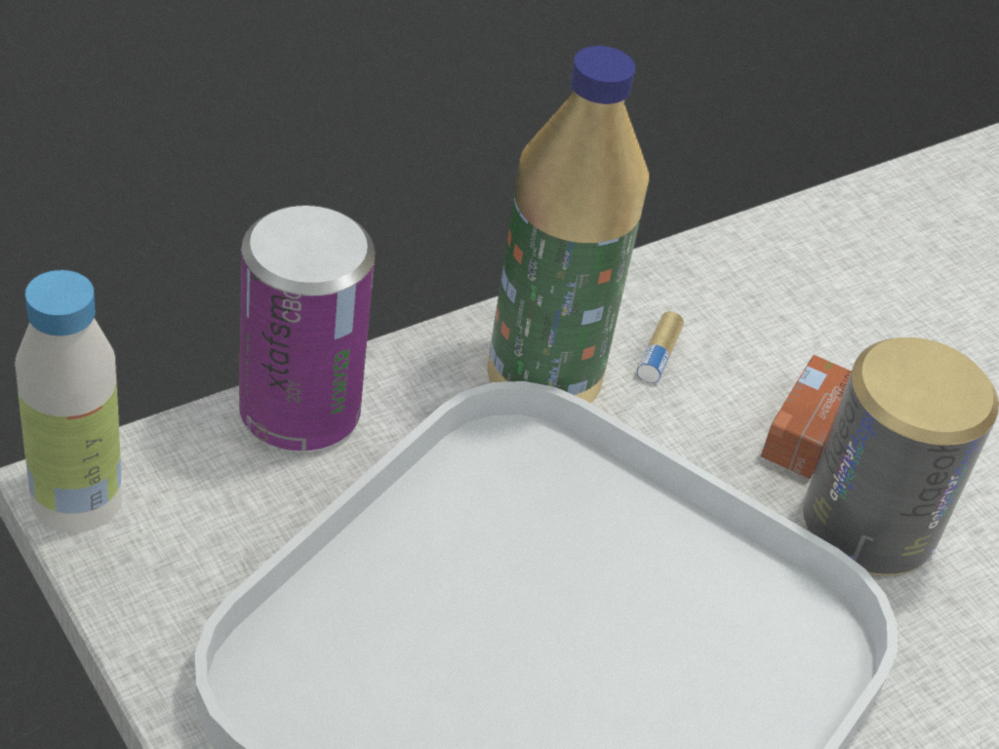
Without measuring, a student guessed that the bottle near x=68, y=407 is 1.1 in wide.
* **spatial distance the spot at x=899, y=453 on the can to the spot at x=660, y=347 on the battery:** 7.5 in.
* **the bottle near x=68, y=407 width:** 1.7 in.
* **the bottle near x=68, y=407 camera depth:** 31.5 in.
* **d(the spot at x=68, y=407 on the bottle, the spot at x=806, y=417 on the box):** 15.6 in.
